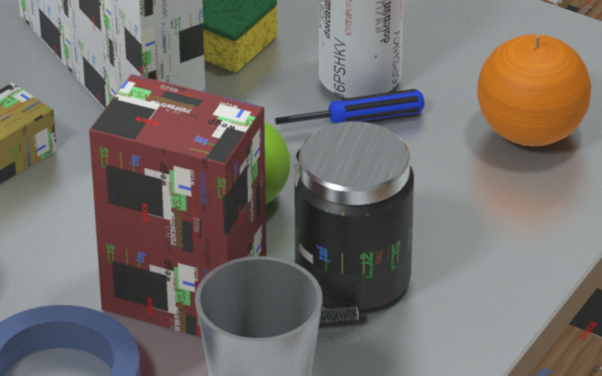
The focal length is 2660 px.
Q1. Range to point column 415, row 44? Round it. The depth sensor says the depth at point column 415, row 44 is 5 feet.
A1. 5 feet

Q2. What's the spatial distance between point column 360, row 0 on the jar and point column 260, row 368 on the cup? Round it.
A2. 1 foot

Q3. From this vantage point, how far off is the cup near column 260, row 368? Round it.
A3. 4 feet

